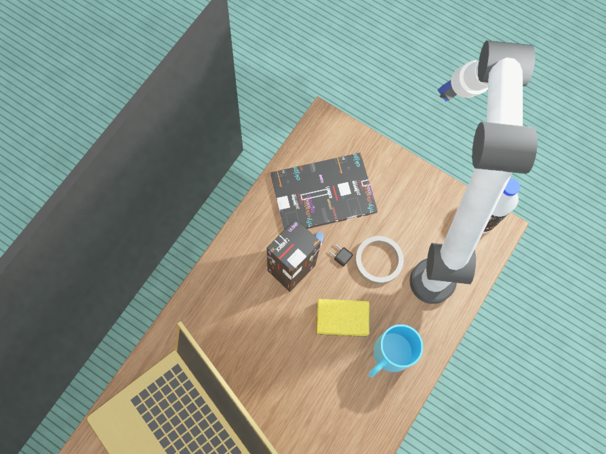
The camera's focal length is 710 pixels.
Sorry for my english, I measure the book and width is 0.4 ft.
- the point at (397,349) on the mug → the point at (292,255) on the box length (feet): 0.9
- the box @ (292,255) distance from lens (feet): 3.7
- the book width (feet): 0.4
